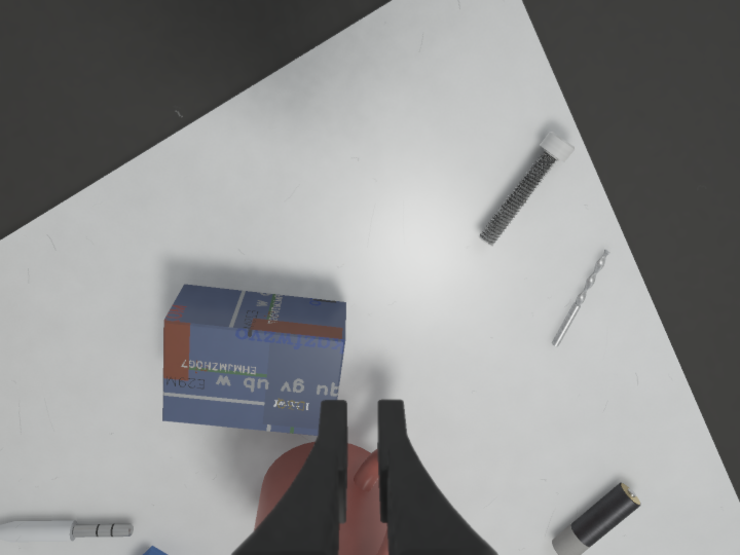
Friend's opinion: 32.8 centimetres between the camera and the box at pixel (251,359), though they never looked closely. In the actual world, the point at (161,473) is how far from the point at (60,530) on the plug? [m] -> 0.061
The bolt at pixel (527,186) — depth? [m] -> 0.268
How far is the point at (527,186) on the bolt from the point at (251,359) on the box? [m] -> 0.133
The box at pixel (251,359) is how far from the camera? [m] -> 0.266
